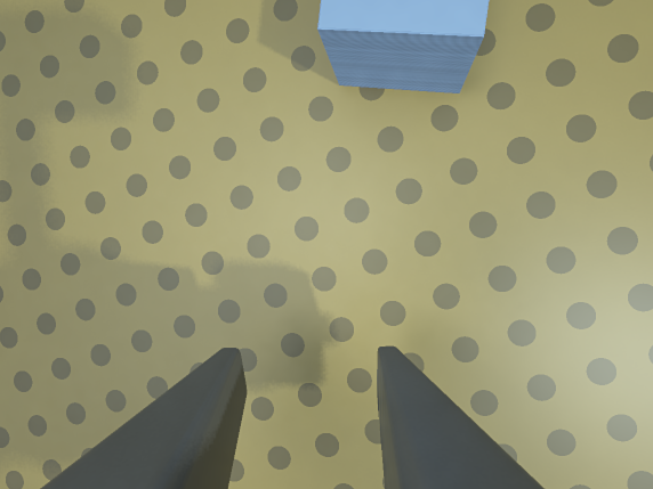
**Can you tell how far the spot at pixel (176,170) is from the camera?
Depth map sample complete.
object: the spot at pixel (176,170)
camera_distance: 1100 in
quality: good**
1100 in can't be right. It looks like about 6.7 in.

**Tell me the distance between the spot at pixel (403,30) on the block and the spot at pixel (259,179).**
3.1 in

